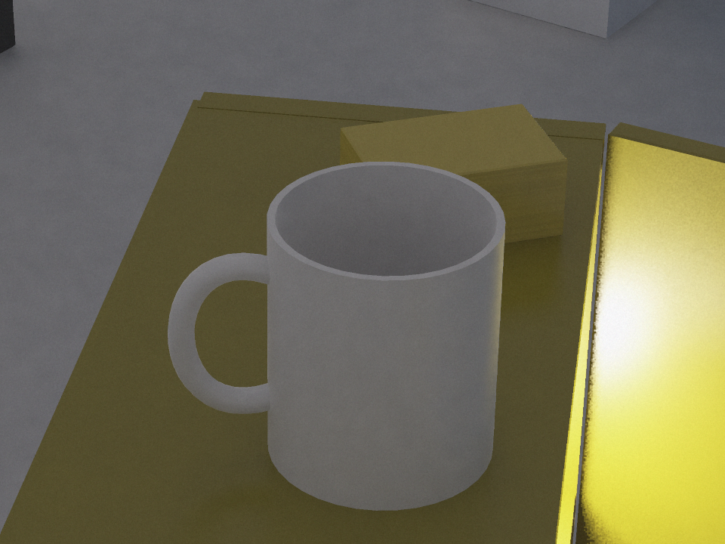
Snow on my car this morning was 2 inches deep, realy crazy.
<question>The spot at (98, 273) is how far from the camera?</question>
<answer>roughly 139 inches</answer>
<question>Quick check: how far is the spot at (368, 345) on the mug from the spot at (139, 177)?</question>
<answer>roughly 117 inches</answer>
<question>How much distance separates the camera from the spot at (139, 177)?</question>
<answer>roughly 148.9 inches</answer>
